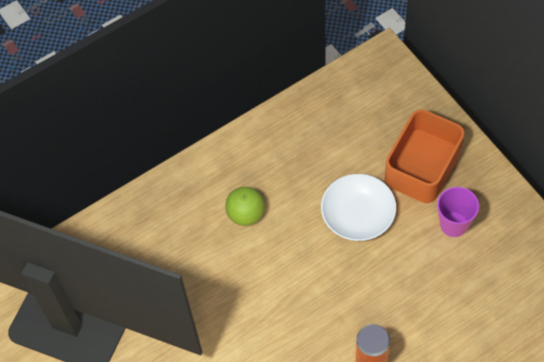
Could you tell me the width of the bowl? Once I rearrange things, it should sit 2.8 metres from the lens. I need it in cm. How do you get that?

Distance ~ 252.4 cm
Edges: (321, 207), (395, 207)
Apparent span = 395 - 321 = 74 px
Focal length ~ 1190 px
Physical span = distance * apparent span / focal length = 252.4 * 74 / 1190 = 15.7 cm
